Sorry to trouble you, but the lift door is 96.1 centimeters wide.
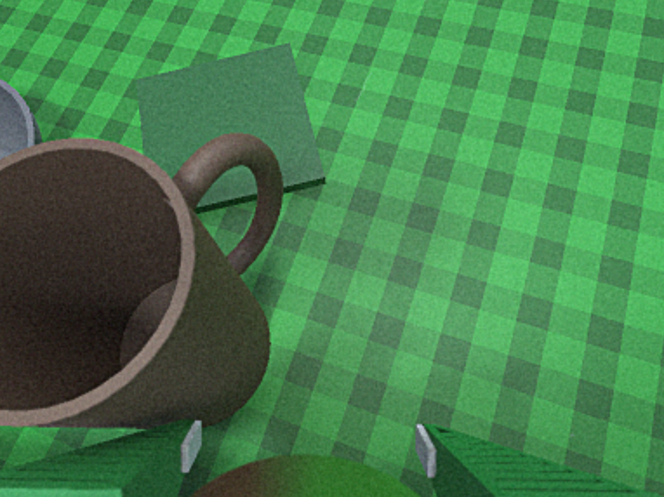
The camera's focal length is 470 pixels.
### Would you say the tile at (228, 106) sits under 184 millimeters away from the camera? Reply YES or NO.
NO

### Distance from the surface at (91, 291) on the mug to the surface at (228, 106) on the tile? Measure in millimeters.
My estimate is 121 millimeters.

